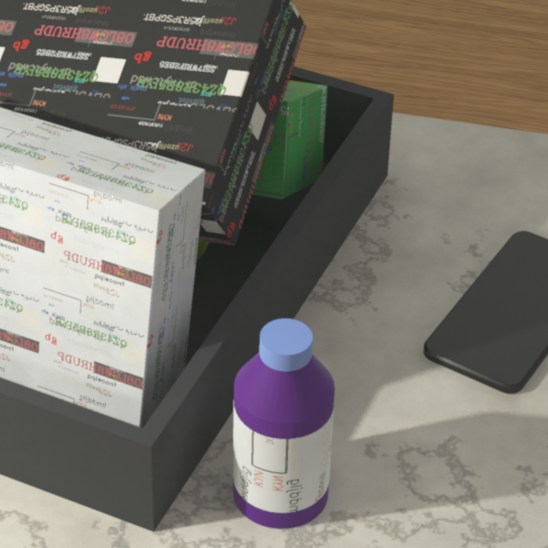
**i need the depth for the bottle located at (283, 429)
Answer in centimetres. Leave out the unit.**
105.6

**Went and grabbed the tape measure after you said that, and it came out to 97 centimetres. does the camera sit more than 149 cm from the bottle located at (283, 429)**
Nope.

